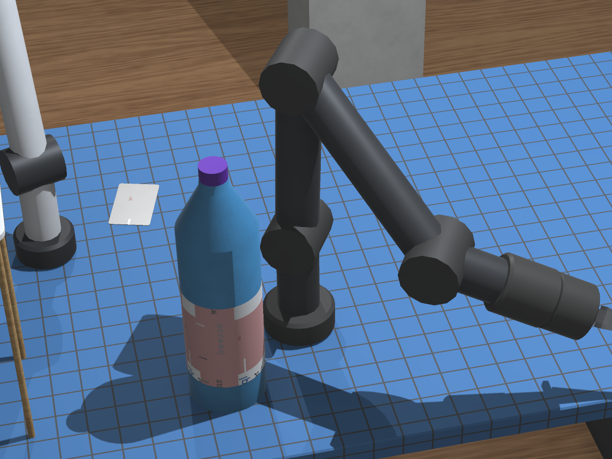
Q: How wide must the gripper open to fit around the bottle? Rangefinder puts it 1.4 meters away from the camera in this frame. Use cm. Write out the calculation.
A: Distance from the camera ≈ 140.0 cm (from the question)
Edges: (179, 287), (261, 281)
Size in pixels = √((261 - 179)² + (287 - 281)²) = 82 px
Focal length ≈ 1530 px
Physical size = distance from the camera × size in pixels / focal length = 140.0 × 82 / 1530 = 7.5 cm
